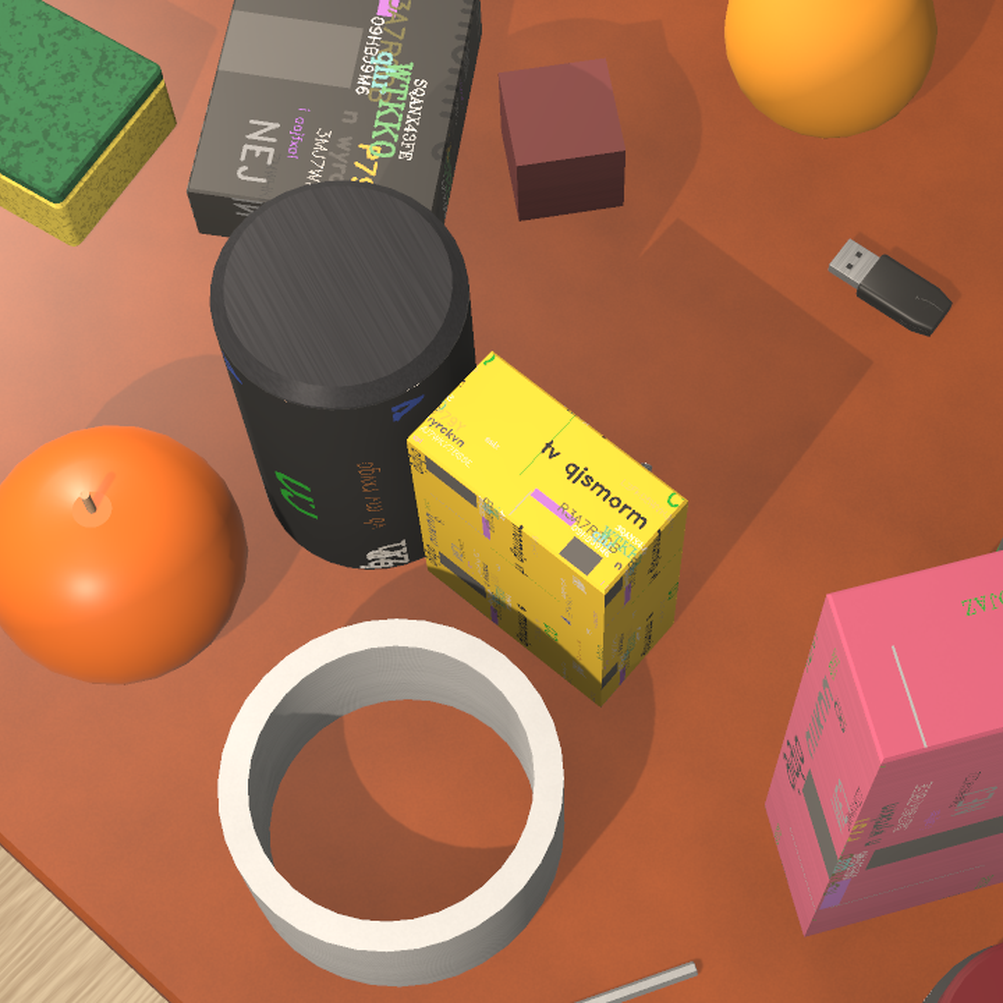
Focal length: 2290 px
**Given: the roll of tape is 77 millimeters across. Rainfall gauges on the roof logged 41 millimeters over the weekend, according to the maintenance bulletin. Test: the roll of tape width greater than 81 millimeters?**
No.

